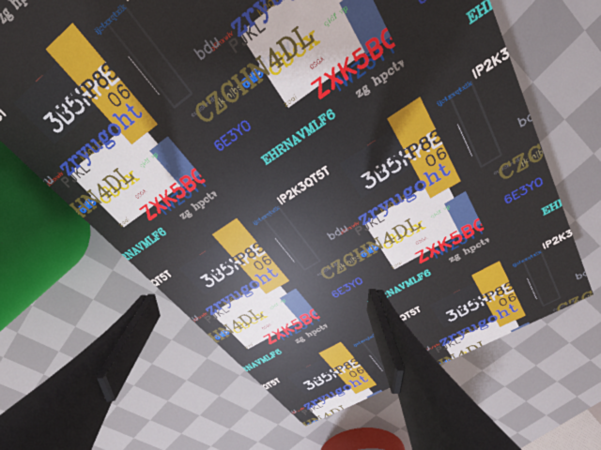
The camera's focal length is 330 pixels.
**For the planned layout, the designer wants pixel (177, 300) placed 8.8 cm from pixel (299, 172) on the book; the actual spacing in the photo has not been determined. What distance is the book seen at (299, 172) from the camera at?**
About 13 cm

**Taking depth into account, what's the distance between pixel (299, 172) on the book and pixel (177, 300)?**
About 8.5 cm

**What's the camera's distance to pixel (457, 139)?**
About 12.6 cm

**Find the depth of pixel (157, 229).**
About 13.9 cm

